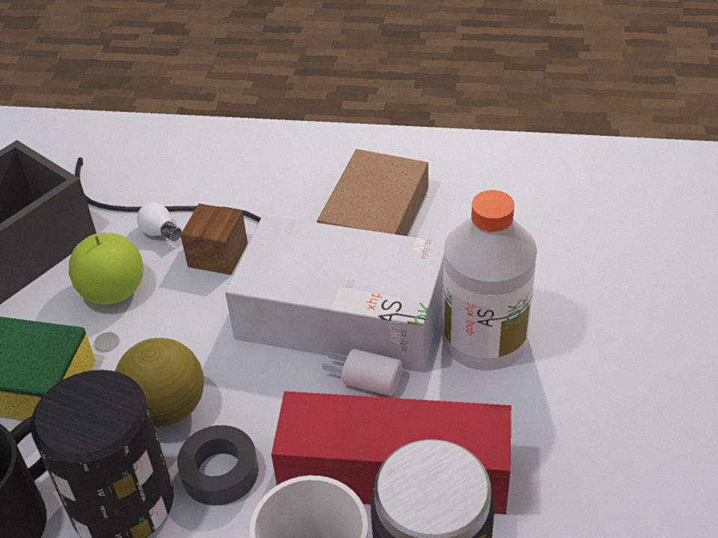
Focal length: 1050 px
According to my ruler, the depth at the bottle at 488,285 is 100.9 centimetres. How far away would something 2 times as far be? 201.8 centimetres
